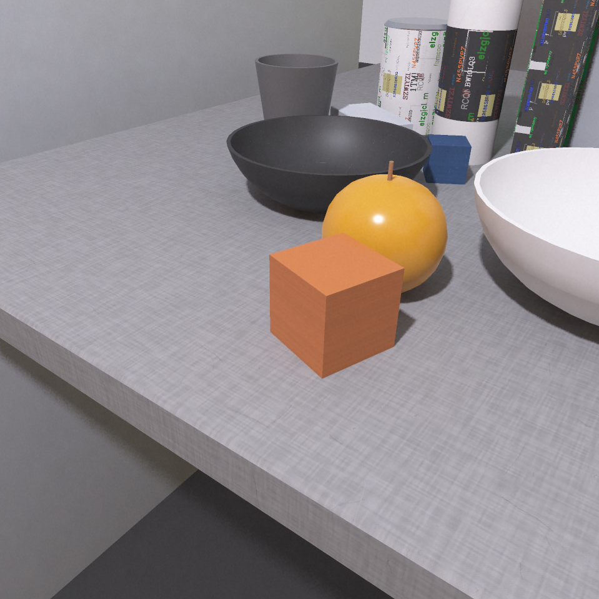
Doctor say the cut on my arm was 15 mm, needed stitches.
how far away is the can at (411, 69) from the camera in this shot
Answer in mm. 562 mm.
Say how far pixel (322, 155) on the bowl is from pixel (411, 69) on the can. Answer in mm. 153 mm.
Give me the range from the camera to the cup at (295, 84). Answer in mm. 504 mm.
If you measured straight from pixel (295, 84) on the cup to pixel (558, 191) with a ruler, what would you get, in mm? 246 mm.
